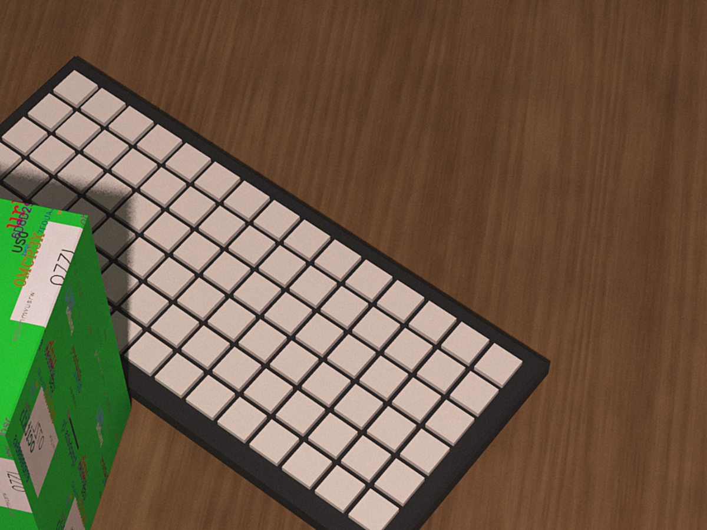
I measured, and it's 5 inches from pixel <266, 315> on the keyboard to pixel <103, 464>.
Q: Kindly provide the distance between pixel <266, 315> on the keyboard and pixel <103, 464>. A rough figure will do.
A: 5 inches
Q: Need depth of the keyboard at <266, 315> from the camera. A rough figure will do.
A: About 42 inches
